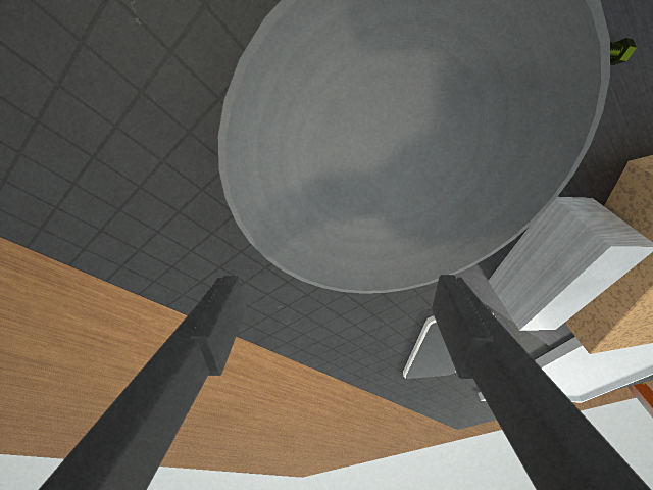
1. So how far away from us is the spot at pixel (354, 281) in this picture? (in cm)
Approximately 19.5 cm
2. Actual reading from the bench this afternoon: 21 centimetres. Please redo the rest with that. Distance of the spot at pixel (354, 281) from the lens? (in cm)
21 cm
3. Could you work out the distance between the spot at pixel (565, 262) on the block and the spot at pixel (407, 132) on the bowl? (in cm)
Approximately 15.4 cm
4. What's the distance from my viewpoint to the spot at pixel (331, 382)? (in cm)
Approximately 223.1 cm
